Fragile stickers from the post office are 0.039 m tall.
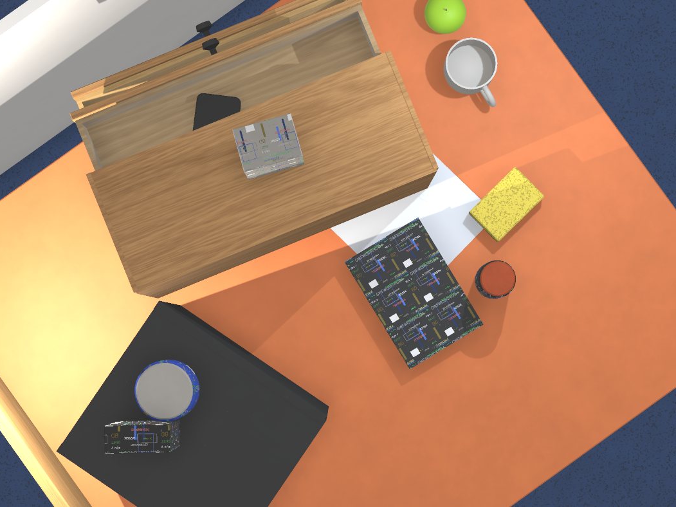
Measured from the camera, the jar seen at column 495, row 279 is 3.7 m away.
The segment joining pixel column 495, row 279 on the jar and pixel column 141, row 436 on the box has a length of 0.8 m.
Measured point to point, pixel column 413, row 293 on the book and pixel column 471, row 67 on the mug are 0.4 m apart.
